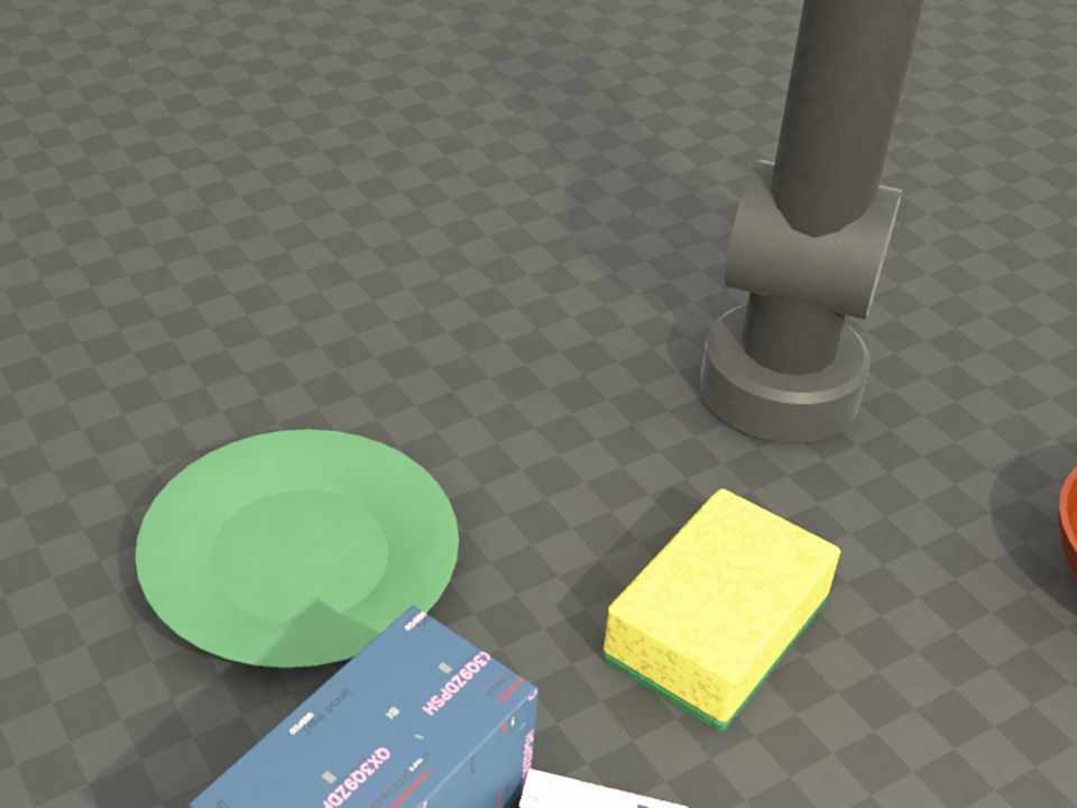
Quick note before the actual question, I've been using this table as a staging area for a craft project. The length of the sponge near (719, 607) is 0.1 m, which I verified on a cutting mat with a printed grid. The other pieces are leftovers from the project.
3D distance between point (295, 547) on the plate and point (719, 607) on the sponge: 0.2 m
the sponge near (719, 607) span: 0.1 m
